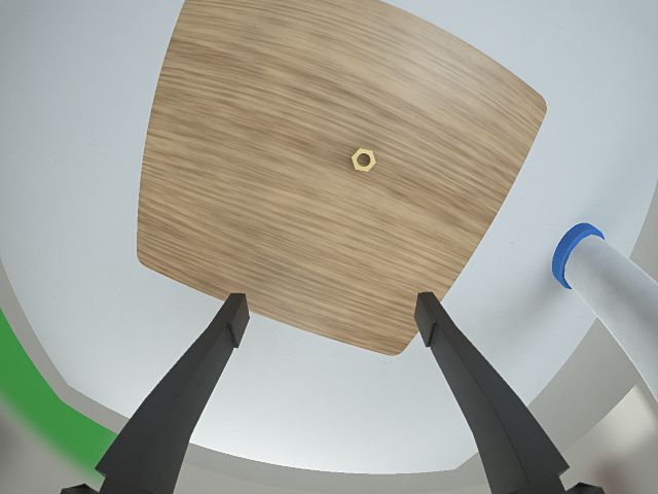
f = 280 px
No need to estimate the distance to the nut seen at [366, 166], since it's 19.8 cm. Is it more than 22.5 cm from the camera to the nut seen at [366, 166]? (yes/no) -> No.
